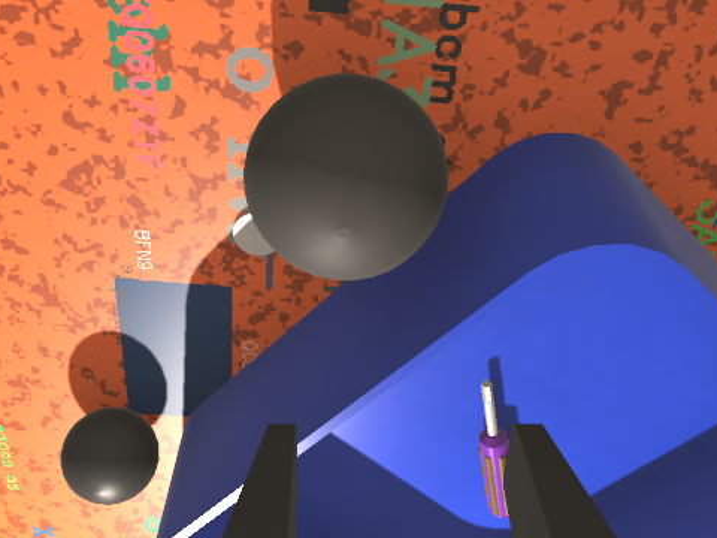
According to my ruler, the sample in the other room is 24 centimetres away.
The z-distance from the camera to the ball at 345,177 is 21.8 centimetres.
